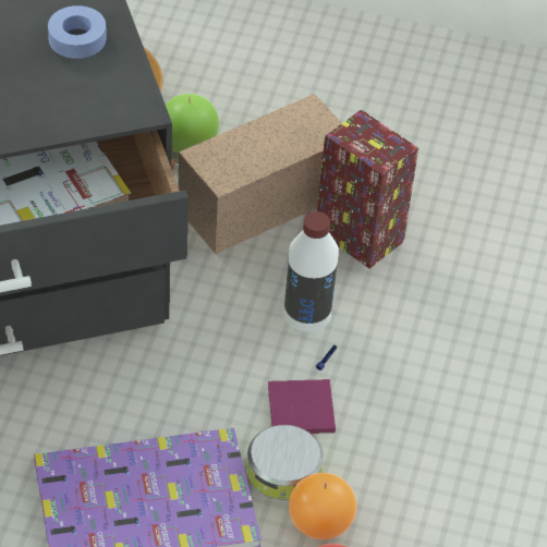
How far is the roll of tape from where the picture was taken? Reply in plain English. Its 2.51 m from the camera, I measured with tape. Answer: The answer is 2.51 m.
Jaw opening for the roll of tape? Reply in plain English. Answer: 0.07 m wide.
